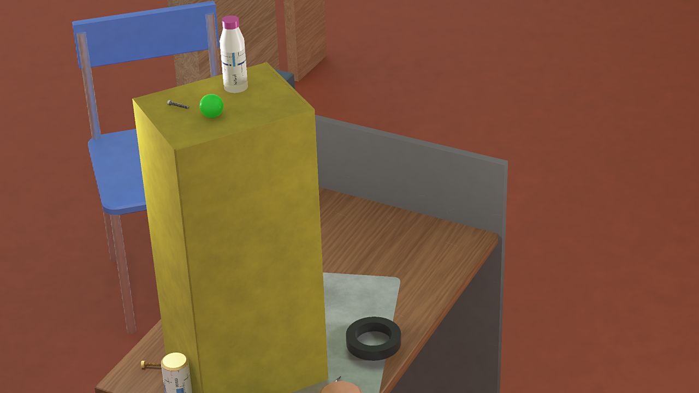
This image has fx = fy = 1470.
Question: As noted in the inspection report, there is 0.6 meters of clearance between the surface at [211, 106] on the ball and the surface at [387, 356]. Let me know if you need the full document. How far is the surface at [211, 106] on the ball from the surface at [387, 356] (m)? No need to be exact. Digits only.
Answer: 0.6

